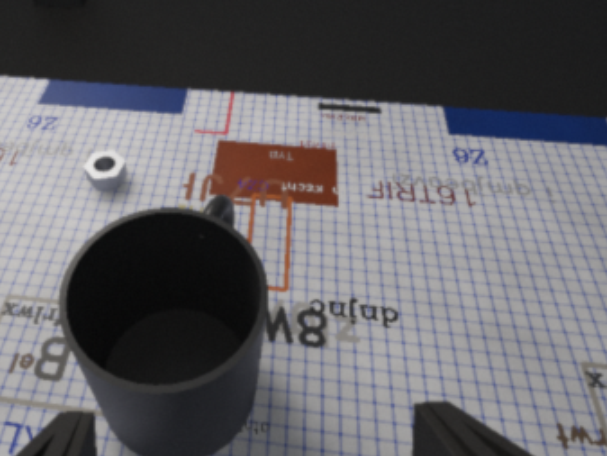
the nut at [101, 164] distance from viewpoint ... 36.6 cm
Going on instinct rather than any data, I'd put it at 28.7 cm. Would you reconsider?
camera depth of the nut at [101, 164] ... 36.6 cm
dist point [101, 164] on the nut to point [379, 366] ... 22.7 cm
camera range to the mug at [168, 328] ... 30.1 cm
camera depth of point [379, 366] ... 31.2 cm
